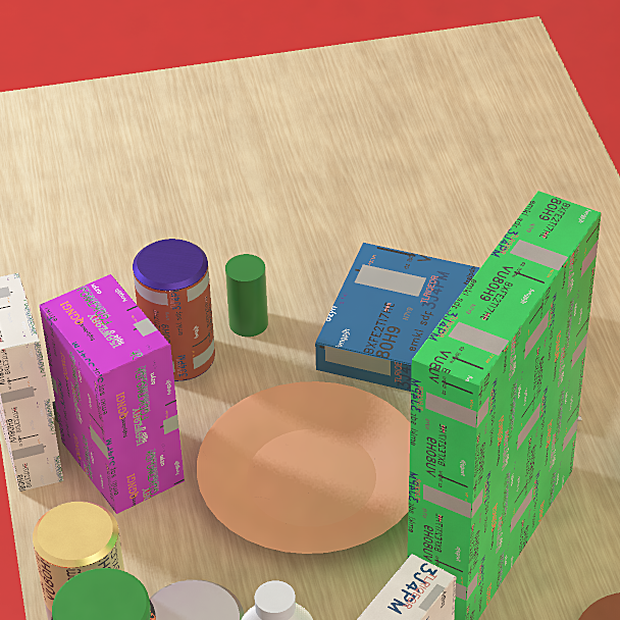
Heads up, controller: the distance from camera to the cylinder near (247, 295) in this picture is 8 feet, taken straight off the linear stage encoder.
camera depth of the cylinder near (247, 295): 8 feet
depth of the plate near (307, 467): 8 feet
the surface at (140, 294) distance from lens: 8 feet
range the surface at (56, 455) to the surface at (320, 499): 1 foot
